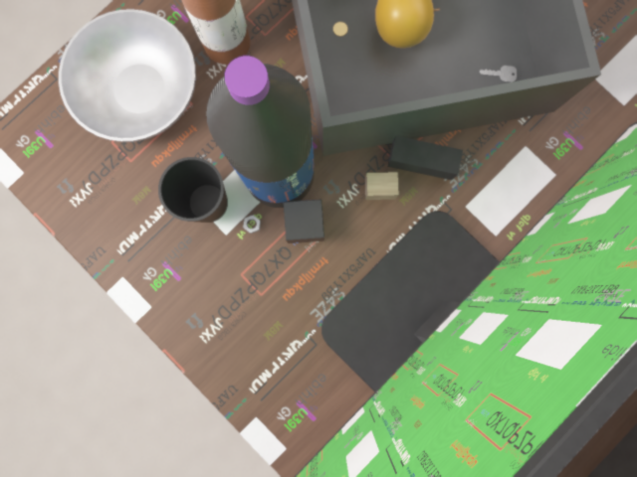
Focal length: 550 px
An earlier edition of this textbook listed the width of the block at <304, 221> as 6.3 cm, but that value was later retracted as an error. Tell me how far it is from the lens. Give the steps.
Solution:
True size ≈ 4.4 cm
Edges: (285, 222), (323, 220)
Size in the image = √((323 − 285)² + (222 − 220)²) = 38 px
Distance = focal length × true size / size in the image = 550 × 4.4 / 38 = 63.7 cm
